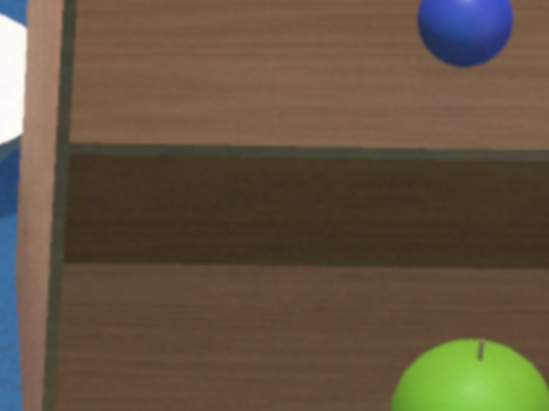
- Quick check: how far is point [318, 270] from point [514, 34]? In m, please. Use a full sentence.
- The Euclidean distance from point [318, 270] to point [514, 34] measures 0.28m.
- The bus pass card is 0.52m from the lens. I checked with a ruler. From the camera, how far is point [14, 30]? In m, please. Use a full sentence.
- The camera is separated from point [14, 30] by 2.06m.
